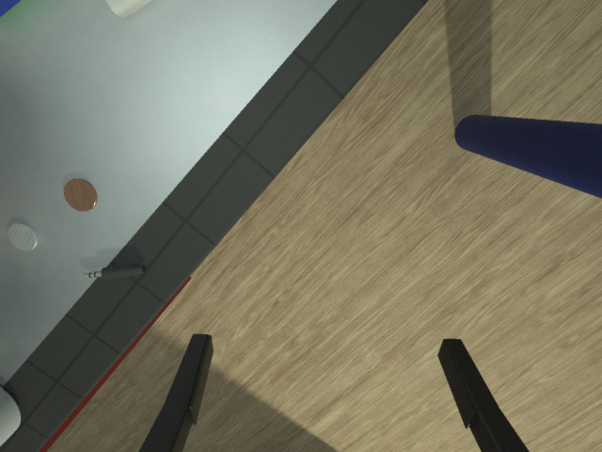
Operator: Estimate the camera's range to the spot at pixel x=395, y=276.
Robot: 108.2 cm
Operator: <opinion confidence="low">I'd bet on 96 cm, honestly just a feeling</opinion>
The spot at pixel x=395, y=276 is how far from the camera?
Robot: 108.2 cm
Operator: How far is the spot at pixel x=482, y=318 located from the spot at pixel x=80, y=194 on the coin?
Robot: 115.1 cm
